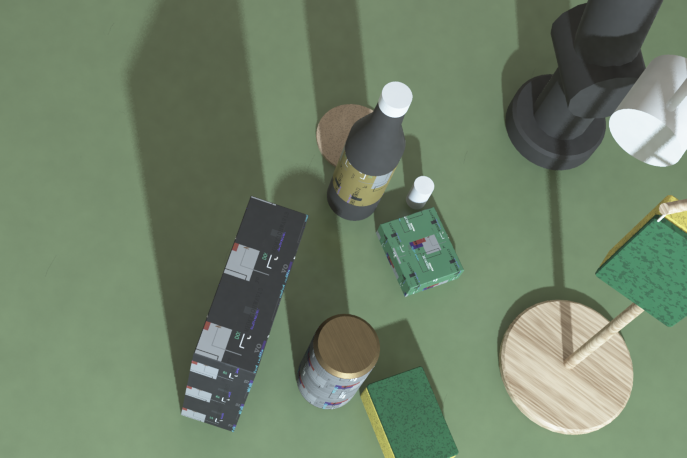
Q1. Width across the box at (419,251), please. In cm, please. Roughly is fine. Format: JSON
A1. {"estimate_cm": 7}

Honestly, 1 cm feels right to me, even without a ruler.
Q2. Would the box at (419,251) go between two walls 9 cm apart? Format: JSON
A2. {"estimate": true}

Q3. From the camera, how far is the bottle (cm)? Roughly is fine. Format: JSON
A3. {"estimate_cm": 116}

